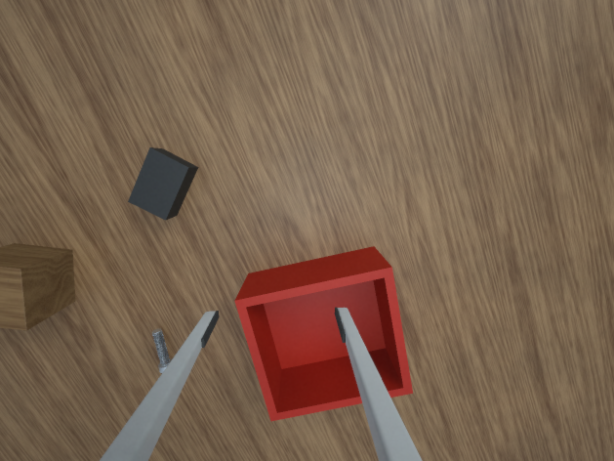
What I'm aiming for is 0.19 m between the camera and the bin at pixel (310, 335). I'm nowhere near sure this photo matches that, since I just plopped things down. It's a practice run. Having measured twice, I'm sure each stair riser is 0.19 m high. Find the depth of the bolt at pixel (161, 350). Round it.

0.26 m

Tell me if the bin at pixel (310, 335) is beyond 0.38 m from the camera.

No

